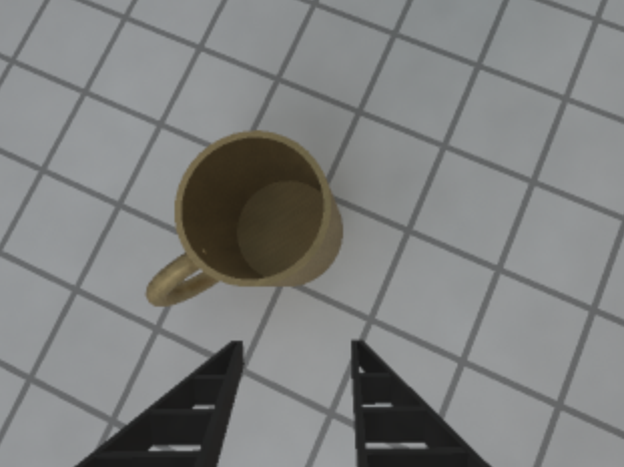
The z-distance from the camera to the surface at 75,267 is 32 cm.
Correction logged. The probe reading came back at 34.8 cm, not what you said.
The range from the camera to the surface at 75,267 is 34.8 cm.
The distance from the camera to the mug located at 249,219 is 33.3 cm.
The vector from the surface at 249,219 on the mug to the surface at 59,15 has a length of 21 cm.
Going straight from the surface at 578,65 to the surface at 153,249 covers 30.8 cm.
